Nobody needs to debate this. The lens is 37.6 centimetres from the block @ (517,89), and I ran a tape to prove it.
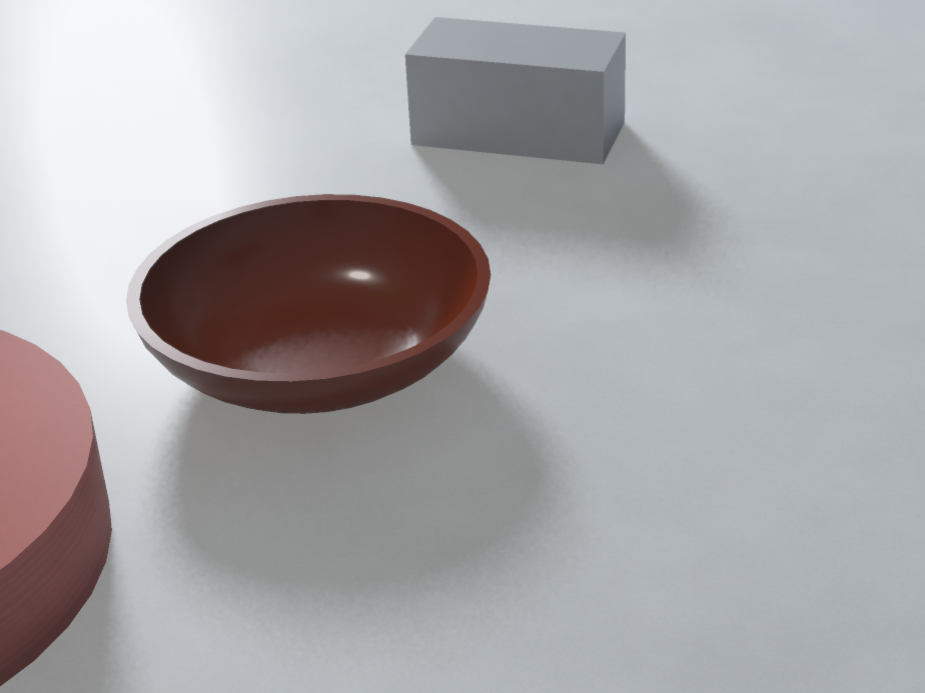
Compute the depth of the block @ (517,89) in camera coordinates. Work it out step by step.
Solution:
Depth = 37.6 cm (given)
So the depth is 37.6 cm.
